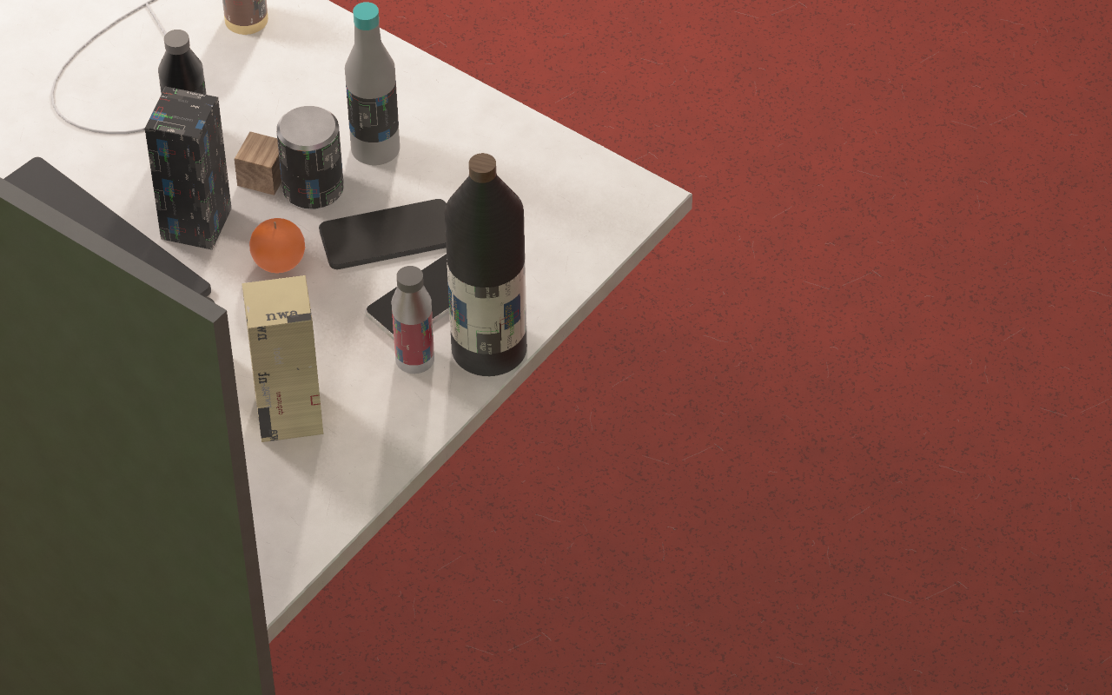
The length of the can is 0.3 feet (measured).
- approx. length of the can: 0.3 feet.
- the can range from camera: 9.6 feet.
